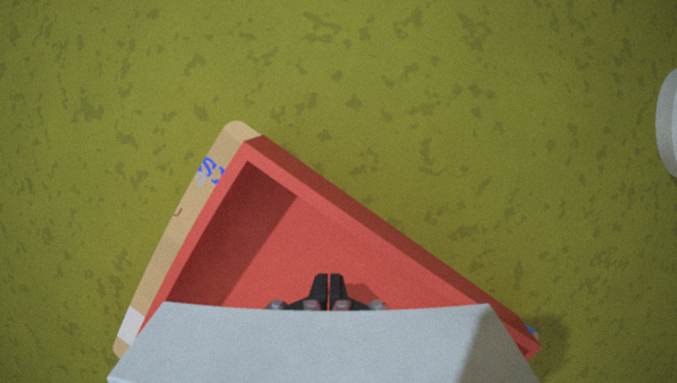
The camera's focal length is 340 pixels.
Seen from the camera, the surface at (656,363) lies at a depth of 23cm.
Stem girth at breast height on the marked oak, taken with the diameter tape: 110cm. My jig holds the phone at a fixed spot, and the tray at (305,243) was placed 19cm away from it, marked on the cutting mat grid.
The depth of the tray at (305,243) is 19cm.
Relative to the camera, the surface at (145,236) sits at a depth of 19cm.
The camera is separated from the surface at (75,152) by 18cm.
